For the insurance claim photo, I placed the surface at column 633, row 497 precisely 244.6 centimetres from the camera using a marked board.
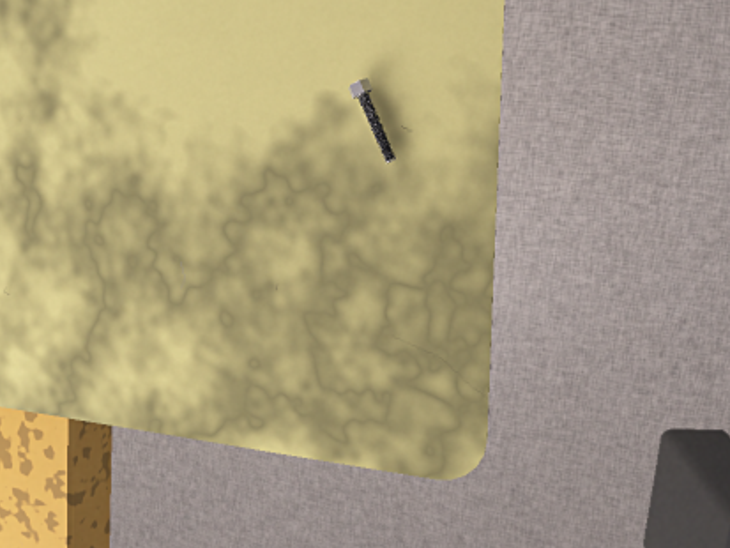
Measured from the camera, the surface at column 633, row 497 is 244.6 centimetres away.
